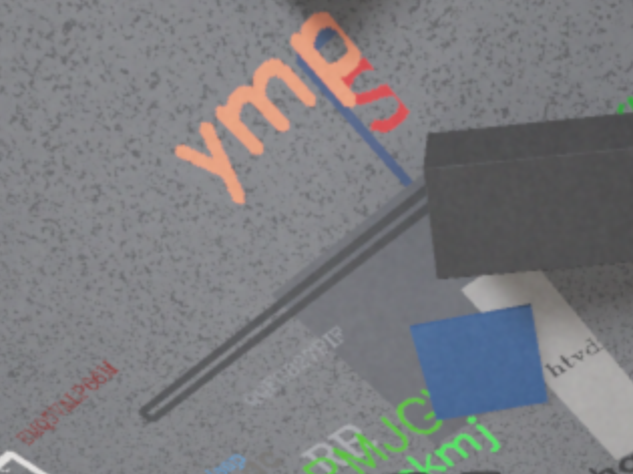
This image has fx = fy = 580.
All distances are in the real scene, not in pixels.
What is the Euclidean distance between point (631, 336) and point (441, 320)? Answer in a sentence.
The direct distance between point (631, 336) and point (441, 320) works out to 7.7 cm.
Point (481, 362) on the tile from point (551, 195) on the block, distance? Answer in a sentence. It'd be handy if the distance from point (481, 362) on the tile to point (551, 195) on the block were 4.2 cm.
Going straight from point (481, 362) on the tile to point (551, 195) on the block covers 9.5 cm.
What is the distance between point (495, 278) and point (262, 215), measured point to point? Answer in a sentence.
A straight line from point (495, 278) to point (262, 215) would be 8.9 cm long.
